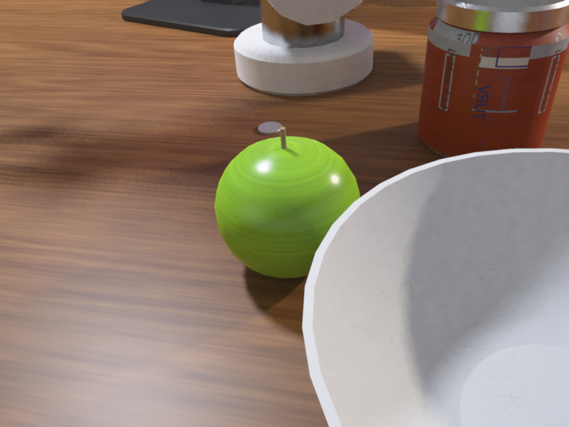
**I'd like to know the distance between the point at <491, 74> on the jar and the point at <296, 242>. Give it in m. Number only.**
0.168

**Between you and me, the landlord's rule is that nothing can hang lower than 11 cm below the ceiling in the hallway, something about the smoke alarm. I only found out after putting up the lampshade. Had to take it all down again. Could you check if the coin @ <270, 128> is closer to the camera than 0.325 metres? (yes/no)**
no

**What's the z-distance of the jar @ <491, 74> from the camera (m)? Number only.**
0.294

